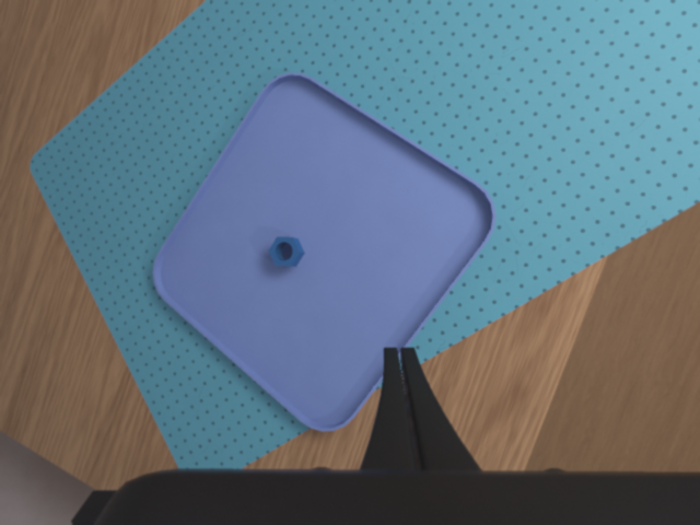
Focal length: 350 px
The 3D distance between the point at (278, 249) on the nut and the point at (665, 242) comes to 116.6 centimetres.
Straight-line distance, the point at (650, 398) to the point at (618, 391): 7.9 centimetres.
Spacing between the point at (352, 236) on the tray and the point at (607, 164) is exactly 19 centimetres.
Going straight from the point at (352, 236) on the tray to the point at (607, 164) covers 19 centimetres.
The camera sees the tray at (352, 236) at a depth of 28 centimetres.
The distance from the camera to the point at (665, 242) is 89.8 centimetres.
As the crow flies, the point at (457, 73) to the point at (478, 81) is 1.7 centimetres.
